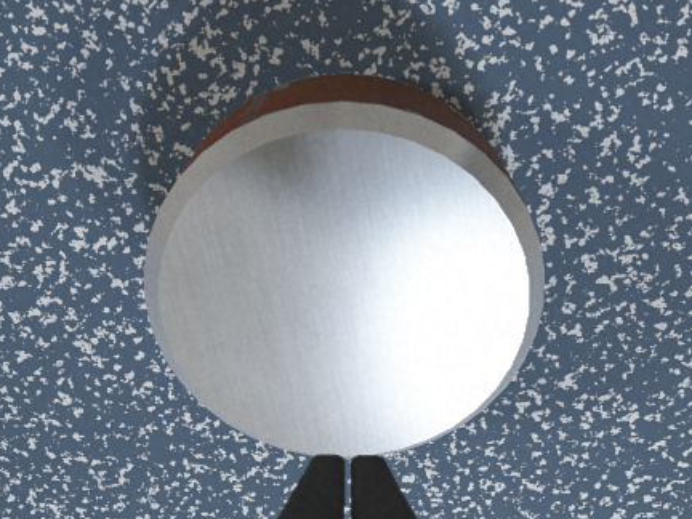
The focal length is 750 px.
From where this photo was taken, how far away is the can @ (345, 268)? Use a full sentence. Along the camera's viewing axis, the can @ (345, 268) is 0.153 m out.
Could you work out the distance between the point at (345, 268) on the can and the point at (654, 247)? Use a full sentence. The 3D distance between the point at (345, 268) on the can and the point at (654, 247) comes to 0.084 m.
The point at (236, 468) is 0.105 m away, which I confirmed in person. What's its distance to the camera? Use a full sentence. Seen from the camera, the point at (236, 468) lies at a depth of 0.105 m.
